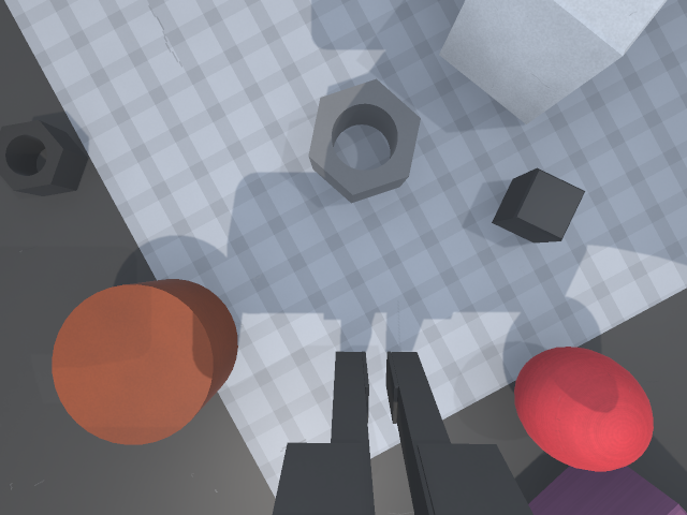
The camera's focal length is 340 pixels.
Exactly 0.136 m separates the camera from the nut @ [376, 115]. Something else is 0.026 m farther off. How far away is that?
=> 0.162 m.
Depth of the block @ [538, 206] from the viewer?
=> Approx. 0.129 m.
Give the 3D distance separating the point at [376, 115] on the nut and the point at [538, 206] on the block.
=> Approx. 0.071 m.
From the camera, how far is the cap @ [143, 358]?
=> Approx. 0.12 m.
